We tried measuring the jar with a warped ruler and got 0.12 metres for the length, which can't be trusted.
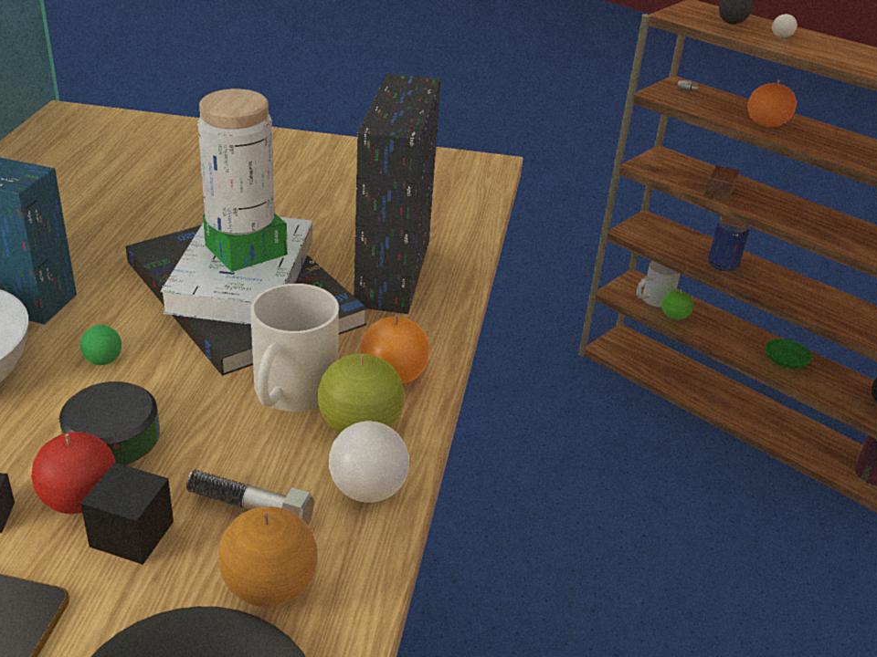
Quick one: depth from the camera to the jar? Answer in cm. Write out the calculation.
Real size ~ 14.2 cm
Edges: (233, 89), (238, 233)
Size in pixels = sqrt((238 - 233)**2 + (233 - 89)**2) = 144 px
Focal length ~ 990 px
Distance from the camera = focal length * real size / size in pixels = 990 * 14.2 / 144 = 97.6 cm
